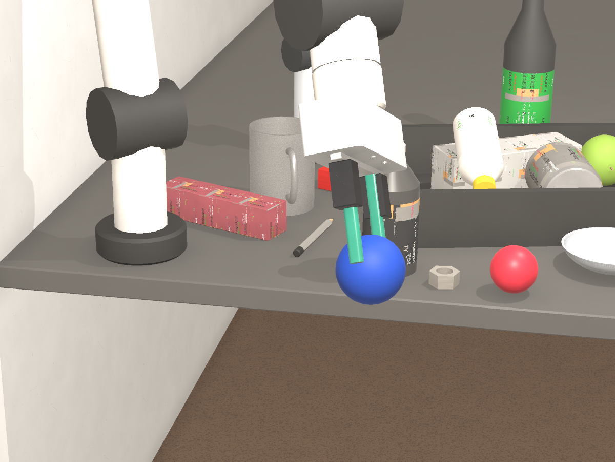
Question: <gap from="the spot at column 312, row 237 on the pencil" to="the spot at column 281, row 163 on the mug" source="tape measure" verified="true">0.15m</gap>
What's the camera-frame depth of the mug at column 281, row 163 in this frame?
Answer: The camera is 2.07m from the mug at column 281, row 163.

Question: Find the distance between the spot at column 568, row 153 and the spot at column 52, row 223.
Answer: 0.82m

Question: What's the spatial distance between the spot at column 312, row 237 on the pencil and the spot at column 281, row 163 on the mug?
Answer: The answer is 0.15m.

